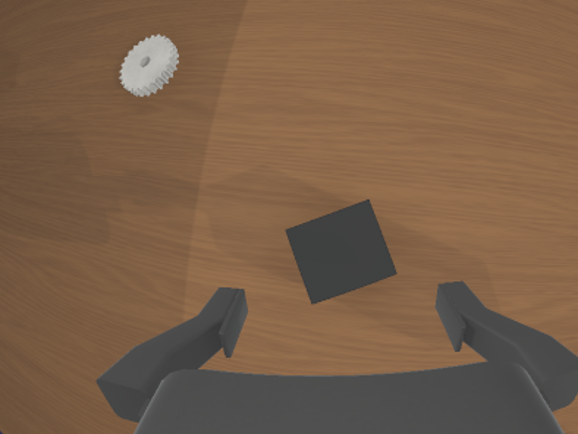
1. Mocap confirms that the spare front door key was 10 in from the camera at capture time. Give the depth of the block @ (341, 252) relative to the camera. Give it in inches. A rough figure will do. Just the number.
6
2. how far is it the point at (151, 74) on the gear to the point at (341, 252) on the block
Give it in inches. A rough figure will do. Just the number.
7
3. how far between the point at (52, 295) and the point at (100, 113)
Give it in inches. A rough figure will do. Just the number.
6
